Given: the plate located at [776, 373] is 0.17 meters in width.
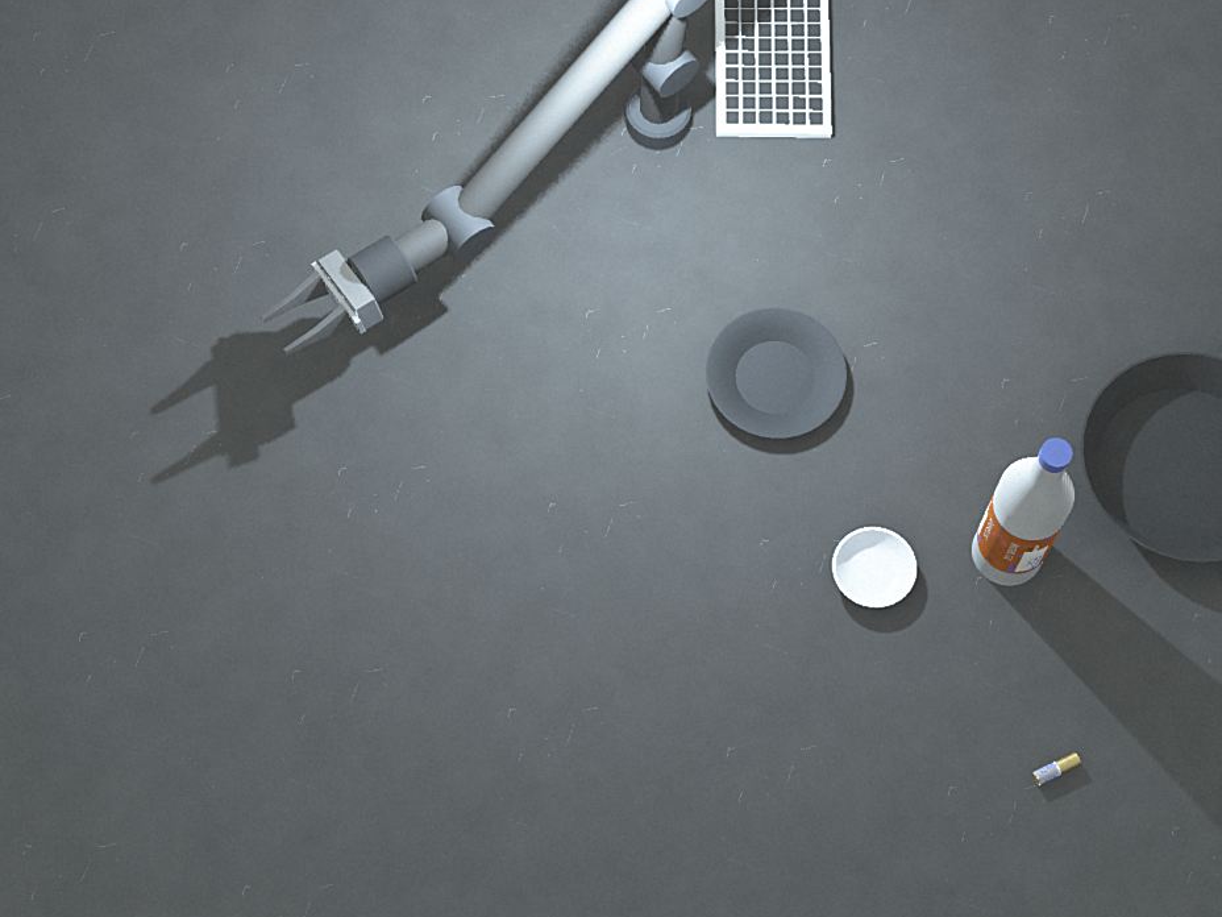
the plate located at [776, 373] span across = 0.17 meters
